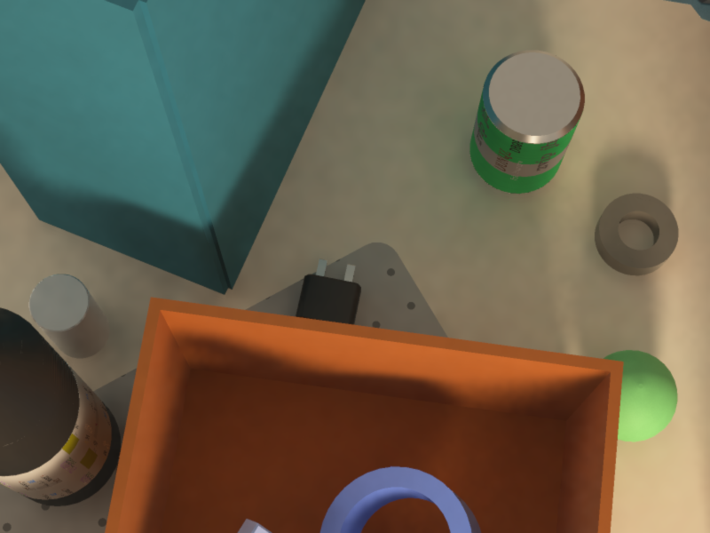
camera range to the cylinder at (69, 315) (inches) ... 35.2
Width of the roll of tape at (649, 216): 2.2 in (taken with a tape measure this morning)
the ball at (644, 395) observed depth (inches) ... 32.8
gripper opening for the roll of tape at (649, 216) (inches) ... 2.2
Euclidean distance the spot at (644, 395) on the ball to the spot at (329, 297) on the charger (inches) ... 8.9
